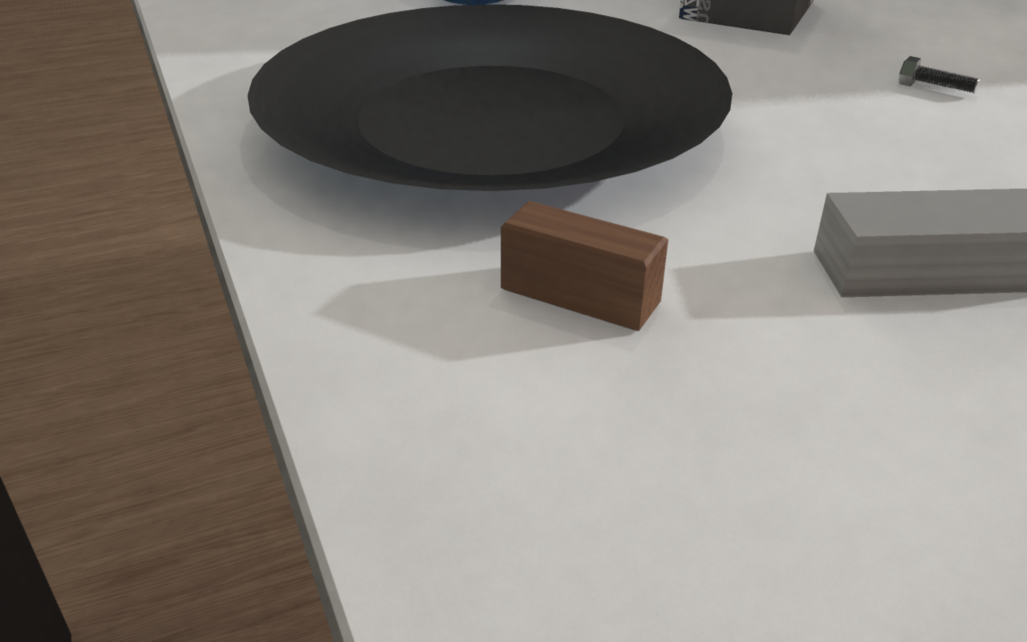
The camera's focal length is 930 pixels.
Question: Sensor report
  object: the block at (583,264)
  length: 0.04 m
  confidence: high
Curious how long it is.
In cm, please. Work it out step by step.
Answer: Physical size ≈ 4.0 cm (your figure)
There's nothing to calculate: the length is 4.0 cm.
